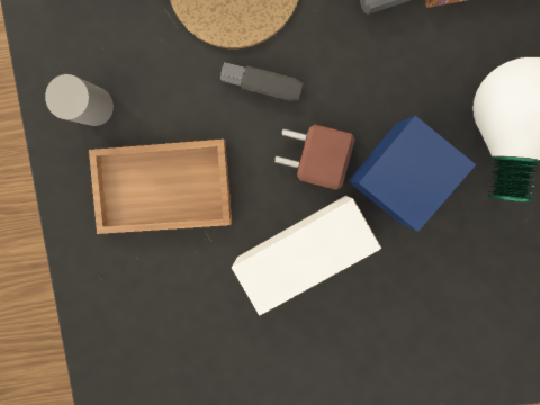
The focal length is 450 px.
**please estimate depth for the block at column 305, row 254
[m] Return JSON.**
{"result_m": 0.282}

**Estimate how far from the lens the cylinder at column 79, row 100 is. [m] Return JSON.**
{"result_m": 0.277}

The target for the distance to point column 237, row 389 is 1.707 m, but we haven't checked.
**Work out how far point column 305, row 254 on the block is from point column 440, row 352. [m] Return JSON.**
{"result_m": 0.129}

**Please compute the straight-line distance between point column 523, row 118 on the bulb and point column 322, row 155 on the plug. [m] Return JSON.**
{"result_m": 0.117}

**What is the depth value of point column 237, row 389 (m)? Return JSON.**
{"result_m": 0.328}

